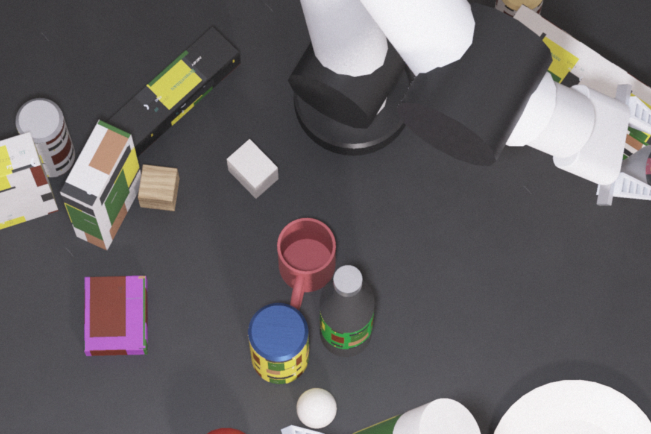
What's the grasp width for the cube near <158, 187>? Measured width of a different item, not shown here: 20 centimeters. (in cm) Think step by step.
Depth: about 259.9 cm
Endpoints: (140, 185), (177, 190)
Size in the image = sqrt((177 - 140)^2 + (190 - 185)^2) = 37 px
Focal length: about 2260 px
Real size = depth * size in the image / focal length = 259.9 * 37 / 2260 = 4.3 cm
